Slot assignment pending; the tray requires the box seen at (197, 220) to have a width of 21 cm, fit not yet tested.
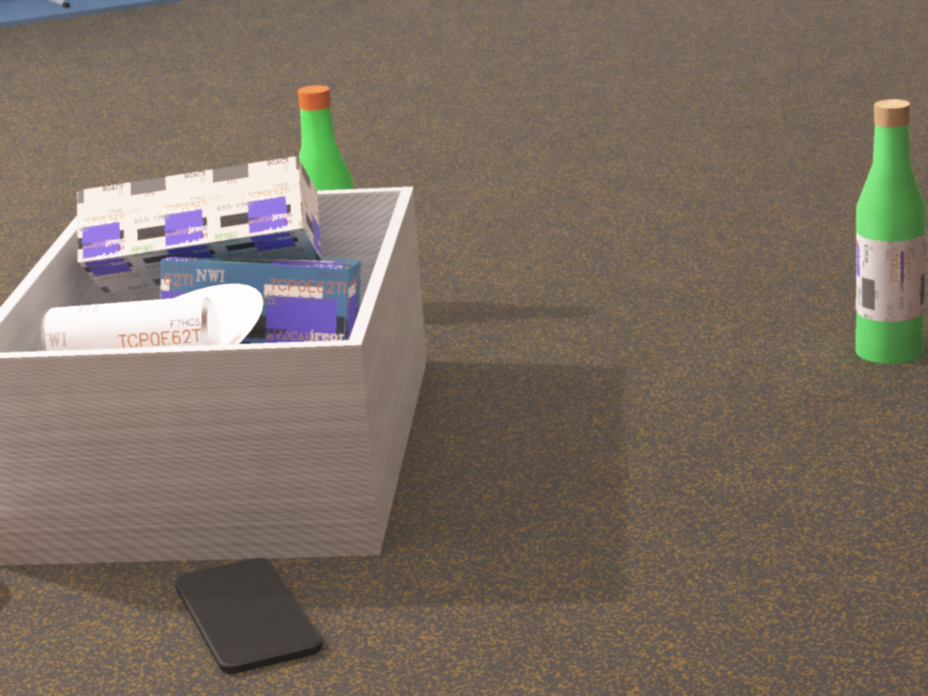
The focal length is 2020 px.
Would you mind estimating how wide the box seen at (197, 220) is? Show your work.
Distance from the camera ≈ 174.4 cm
Opposite edges: (189, 173), (202, 257)
Size in pixels = √((202 - 189)² + (257 - 173)²) = 85 px
Physical size = distance from the camera × size in pixels / focal length = 174.4 × 85 / 2020 = 7.3 cm
